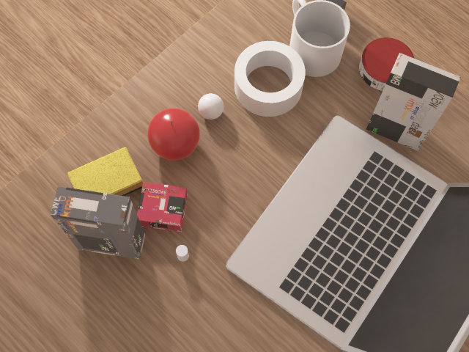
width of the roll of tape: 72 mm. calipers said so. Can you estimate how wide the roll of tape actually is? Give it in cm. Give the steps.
Real size = 7.2 cm, as given
There's nothing to calculate: the width is 7.2 cm.
